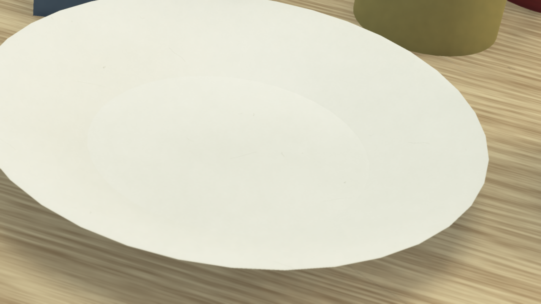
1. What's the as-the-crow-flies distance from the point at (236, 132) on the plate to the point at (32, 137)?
About 70 millimetres.
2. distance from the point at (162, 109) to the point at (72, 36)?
About 42 millimetres.
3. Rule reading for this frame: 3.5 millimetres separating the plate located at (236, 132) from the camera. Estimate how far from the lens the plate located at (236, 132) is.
That 3.5 millimetres doesn't fit this picture. I'd estimate 410 millimetres.
